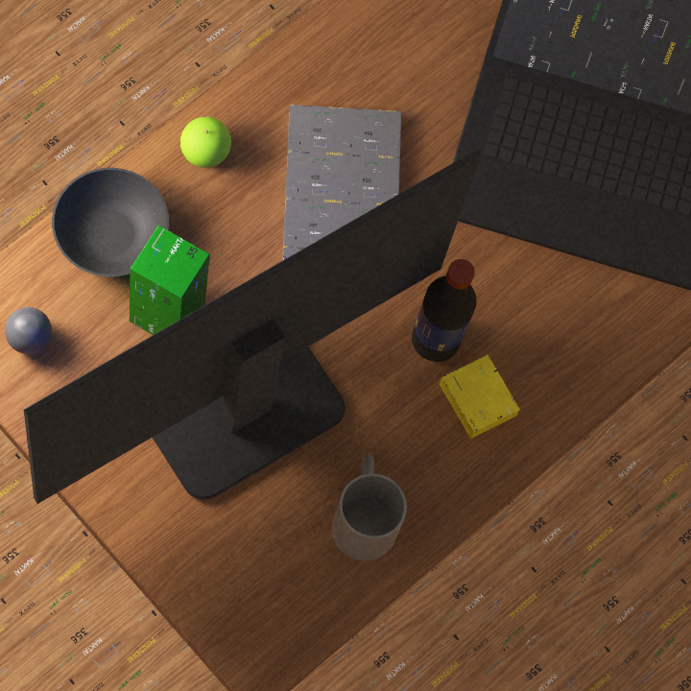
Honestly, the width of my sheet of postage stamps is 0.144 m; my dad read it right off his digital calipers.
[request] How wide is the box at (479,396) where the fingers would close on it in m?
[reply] 0.07
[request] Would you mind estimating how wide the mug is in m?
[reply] 0.08
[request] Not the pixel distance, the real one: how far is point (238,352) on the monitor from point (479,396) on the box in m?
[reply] 0.39
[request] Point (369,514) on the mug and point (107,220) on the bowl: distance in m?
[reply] 0.49
